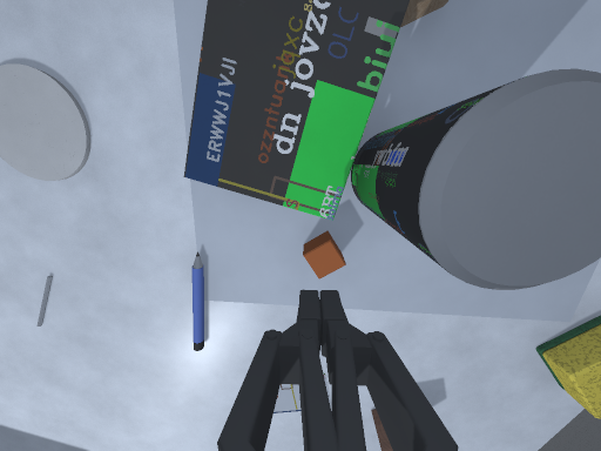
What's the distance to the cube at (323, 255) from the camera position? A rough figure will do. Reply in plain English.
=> Roughly 7 in.
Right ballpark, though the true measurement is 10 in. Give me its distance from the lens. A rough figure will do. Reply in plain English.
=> From what you told me, 10 in.
